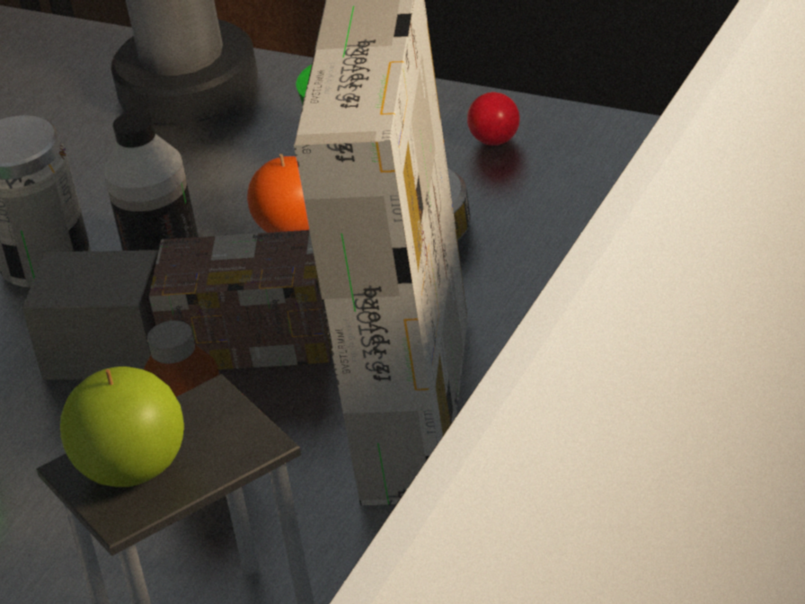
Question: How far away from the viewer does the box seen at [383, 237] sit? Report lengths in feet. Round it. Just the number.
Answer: 5

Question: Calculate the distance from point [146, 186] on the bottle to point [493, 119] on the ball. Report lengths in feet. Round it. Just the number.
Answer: 1

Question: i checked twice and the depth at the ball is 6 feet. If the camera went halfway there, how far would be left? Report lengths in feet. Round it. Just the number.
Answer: 3

